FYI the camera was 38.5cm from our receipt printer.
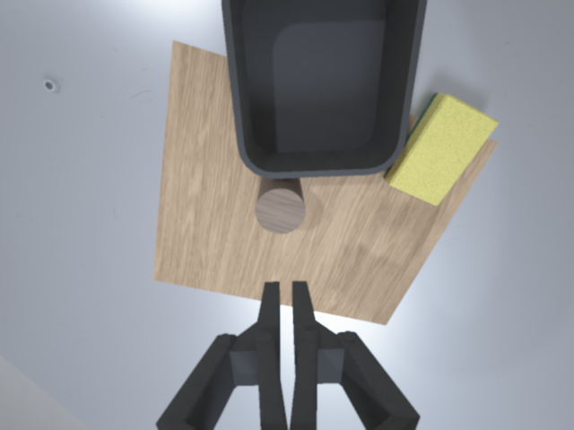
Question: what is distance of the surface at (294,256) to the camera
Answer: 36.1cm

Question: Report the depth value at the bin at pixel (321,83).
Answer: 26.7cm

